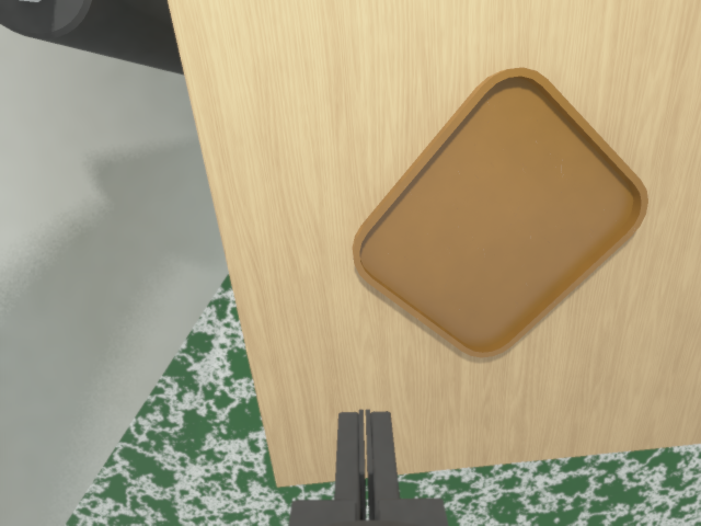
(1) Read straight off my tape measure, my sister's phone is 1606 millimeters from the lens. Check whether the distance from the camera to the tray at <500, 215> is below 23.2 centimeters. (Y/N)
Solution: N
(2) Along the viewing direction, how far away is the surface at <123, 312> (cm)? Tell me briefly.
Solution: The camera is separated from the surface at <123, 312> by 62.2 centimeters.
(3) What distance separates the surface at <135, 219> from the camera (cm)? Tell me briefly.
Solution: The z-distance from the camera to the surface at <135, 219> is 68.5 centimeters.
